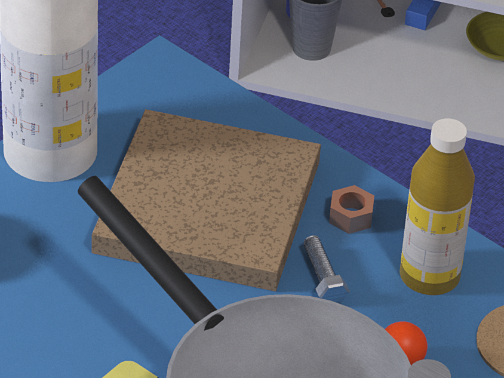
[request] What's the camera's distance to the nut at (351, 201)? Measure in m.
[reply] 2.26
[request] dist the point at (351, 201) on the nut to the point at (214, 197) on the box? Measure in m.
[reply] 0.13
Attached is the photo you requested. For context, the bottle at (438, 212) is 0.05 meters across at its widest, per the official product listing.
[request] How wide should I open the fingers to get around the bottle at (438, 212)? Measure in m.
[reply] 0.05
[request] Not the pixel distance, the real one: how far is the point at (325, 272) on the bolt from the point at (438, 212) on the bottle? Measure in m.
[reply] 0.11
